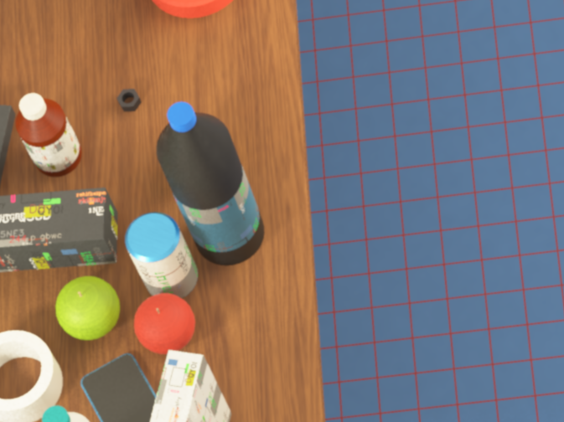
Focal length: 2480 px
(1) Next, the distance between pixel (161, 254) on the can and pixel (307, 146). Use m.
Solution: 1.02
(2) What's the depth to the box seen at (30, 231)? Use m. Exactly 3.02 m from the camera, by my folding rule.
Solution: 3.02
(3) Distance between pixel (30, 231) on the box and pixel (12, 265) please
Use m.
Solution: 0.07
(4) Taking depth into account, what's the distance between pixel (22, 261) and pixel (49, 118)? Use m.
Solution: 0.18
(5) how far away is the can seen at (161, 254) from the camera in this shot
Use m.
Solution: 2.92
